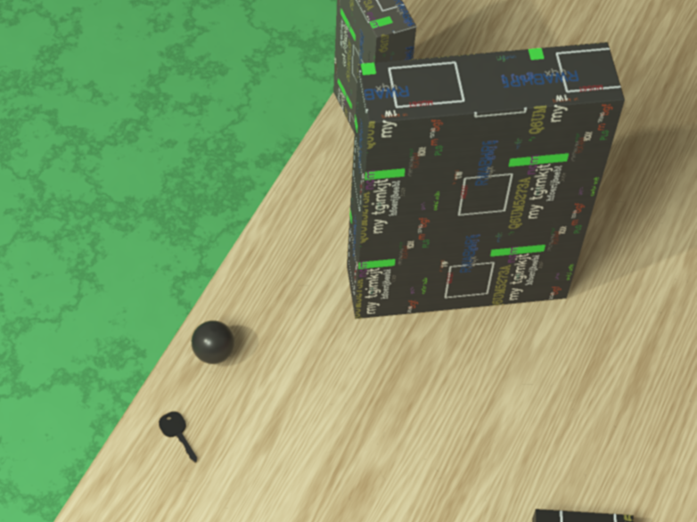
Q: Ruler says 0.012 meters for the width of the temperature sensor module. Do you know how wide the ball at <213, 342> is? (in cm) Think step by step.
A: Depth ≈ 136.4 cm
Edge pixels: (191, 342), (234, 342)
Size in the image = 234 - 191 = 43 px
Focal length ≈ 1530 px
Real size = depth × size in the image / focal length = 136.4 × 43 / 1530 = 3.8 cm
